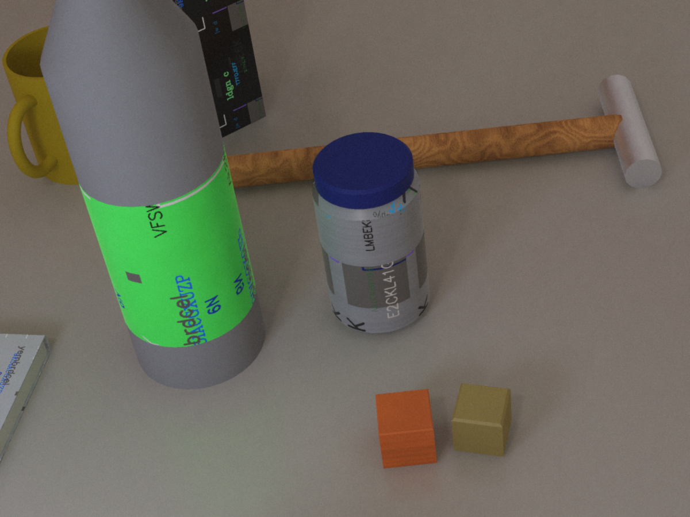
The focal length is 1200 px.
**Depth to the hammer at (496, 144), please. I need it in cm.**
approx. 90.5 centimetres

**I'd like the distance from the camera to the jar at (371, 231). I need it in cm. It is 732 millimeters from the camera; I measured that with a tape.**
73.2 centimetres

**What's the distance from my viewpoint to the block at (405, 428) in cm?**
approx. 69.5 centimetres

